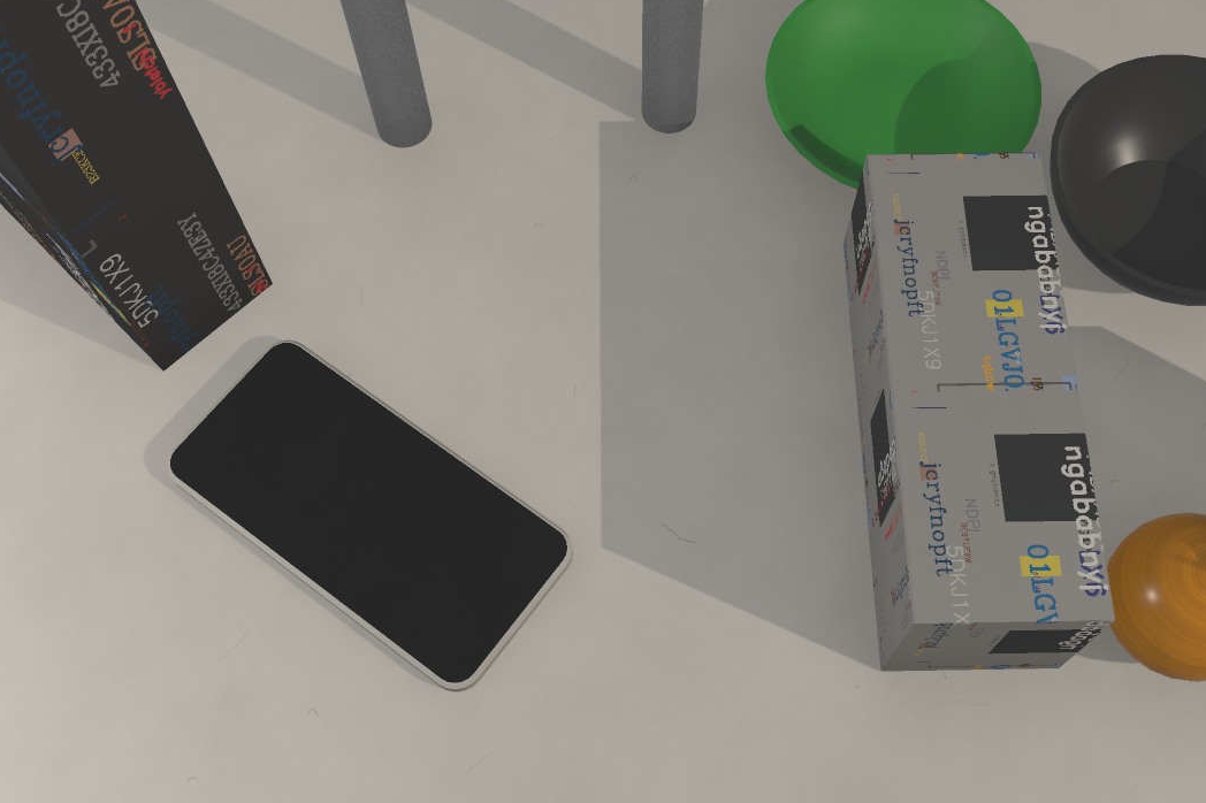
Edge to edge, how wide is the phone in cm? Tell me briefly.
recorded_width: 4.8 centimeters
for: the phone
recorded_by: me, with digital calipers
4.8 centimeters, as you mentioned.
